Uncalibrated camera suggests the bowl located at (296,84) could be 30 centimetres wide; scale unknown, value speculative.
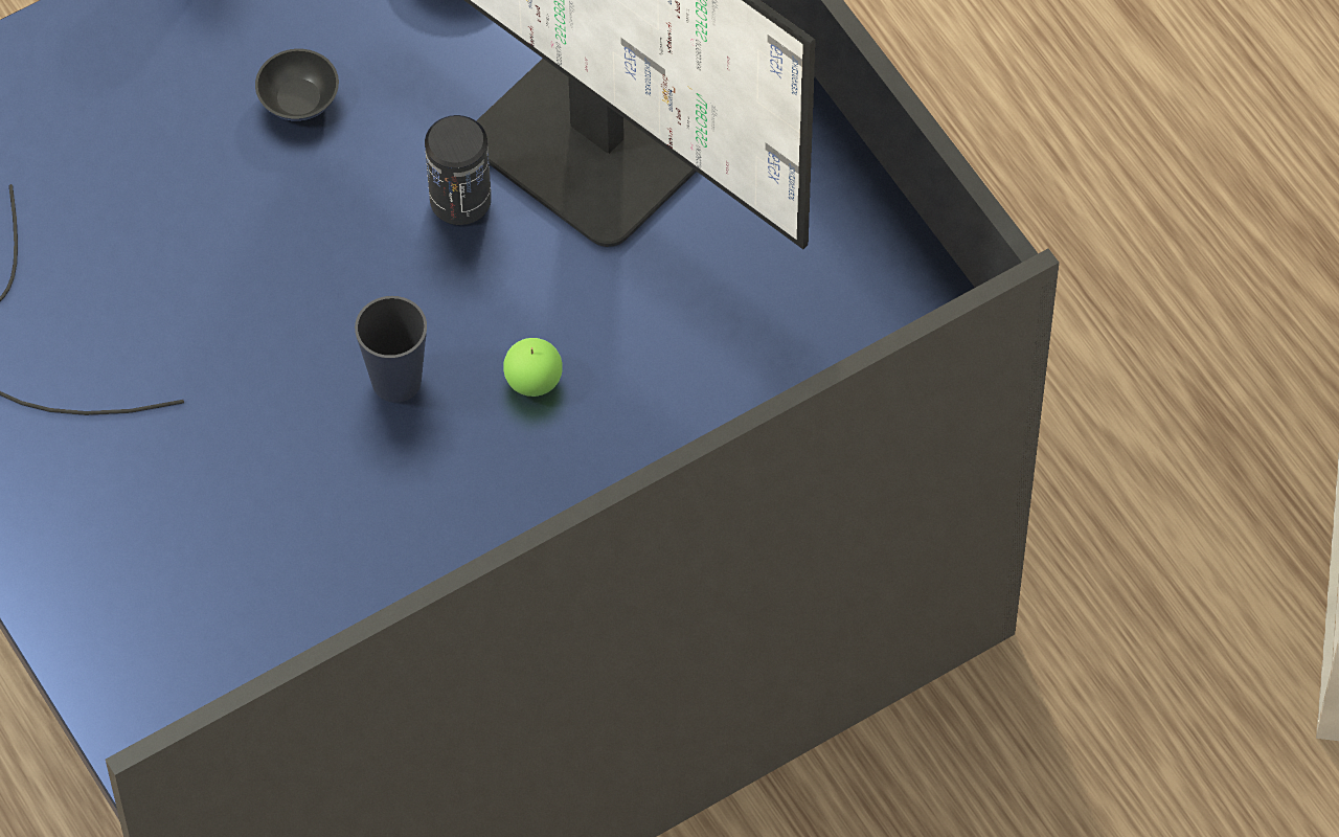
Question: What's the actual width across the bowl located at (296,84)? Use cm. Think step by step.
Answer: Distance from the camera ≈ 542.1 cm
Endpoints: (255, 85), (338, 85)
Size in the image = 338 − 255 = 83 px
Focal length ≈ 5000 px
True size = distance from the camera × size in the image ÷ focal length = 542.1 × 83 ÷ 5000 = 9.0 cm
